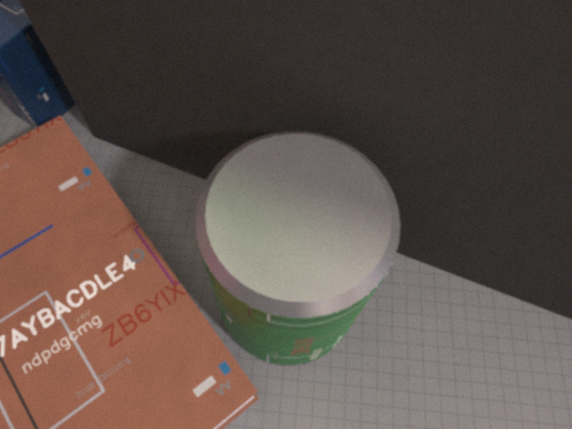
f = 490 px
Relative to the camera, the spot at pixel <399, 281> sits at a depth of 280 mm.
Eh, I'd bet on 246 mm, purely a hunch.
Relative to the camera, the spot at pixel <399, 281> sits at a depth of 280 mm.
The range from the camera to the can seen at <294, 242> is 169 mm.
